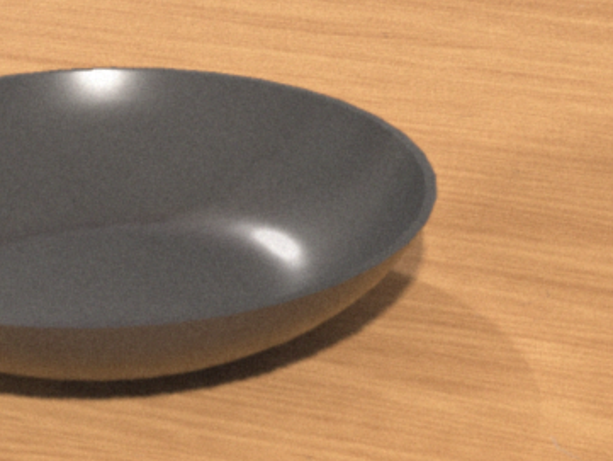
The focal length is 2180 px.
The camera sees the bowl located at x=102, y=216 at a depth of 61.2 cm.
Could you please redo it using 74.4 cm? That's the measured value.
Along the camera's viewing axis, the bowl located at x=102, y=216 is 74.4 cm out.
